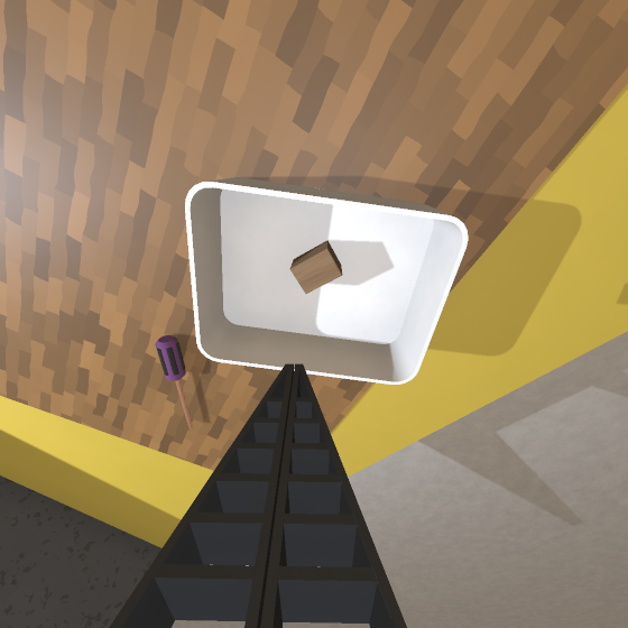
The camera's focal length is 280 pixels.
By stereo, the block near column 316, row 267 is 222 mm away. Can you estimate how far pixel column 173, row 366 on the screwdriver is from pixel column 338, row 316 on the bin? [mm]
About 176 mm.
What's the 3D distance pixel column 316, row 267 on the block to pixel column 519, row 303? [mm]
About 197 mm.
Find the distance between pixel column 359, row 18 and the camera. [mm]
About 176 mm.
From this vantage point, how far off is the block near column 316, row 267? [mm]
222 mm.
